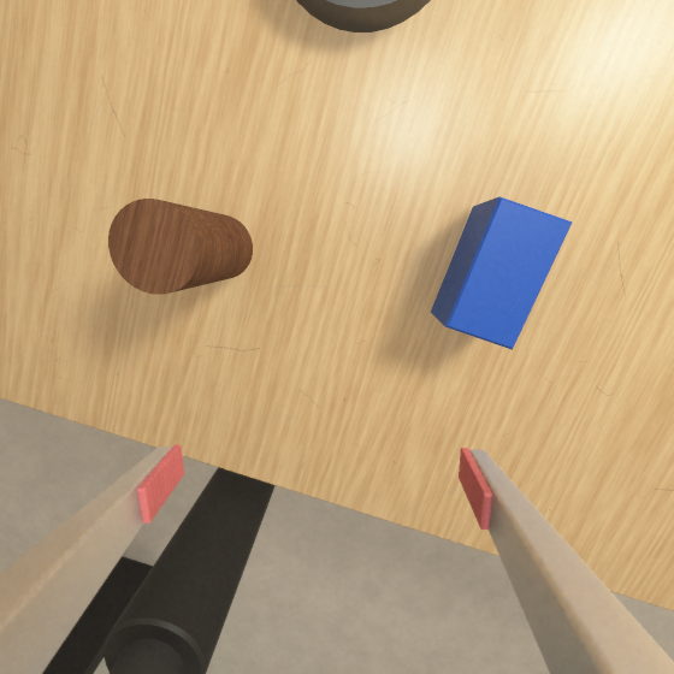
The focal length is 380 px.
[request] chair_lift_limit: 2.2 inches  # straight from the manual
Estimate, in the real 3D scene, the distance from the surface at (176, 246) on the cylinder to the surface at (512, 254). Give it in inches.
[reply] 6.5 inches.
